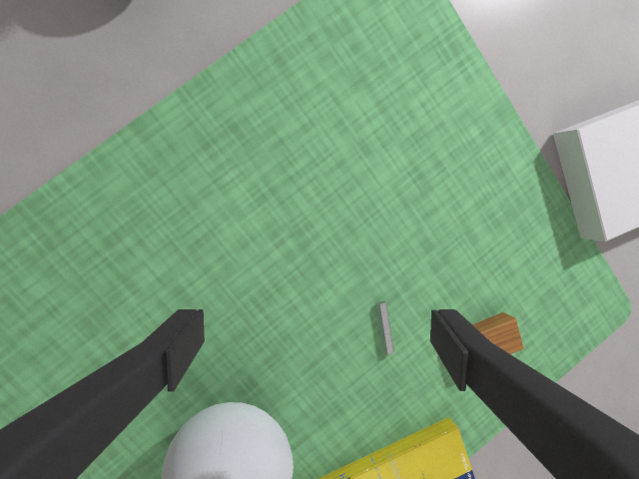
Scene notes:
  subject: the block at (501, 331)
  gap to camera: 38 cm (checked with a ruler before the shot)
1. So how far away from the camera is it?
38 cm.
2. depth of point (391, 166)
37 cm.
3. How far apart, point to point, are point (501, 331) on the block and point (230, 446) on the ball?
22.4 cm.
